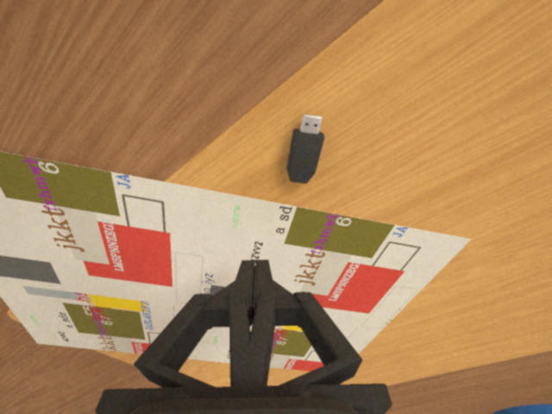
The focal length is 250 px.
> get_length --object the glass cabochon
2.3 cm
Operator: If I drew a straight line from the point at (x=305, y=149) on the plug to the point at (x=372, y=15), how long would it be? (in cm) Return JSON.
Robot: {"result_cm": 4.9}
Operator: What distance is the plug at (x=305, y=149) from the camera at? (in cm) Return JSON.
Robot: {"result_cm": 10.6}
